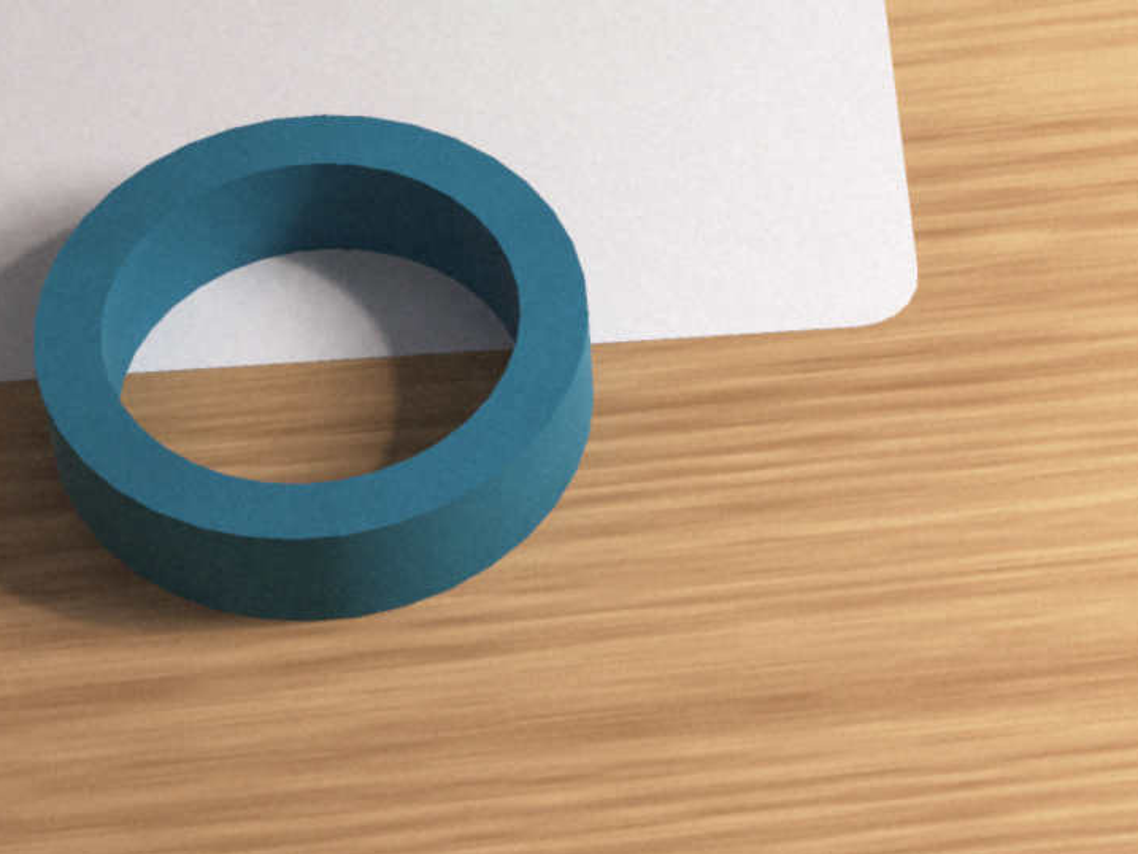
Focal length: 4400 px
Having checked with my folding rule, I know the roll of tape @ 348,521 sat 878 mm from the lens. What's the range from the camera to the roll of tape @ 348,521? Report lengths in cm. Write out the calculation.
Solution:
Depth ≈ 87.8 cm (given)
So the depth is 87.8 cm.
